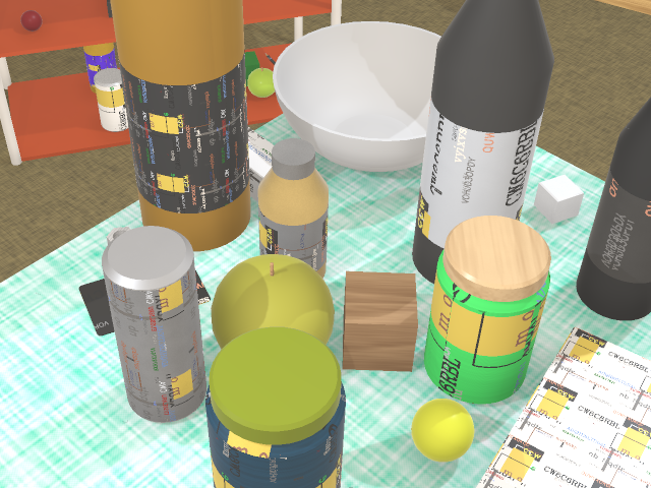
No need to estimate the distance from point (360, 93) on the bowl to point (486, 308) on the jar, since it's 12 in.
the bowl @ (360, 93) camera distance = 29.7 in.
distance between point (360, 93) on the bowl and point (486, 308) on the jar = 12 in.
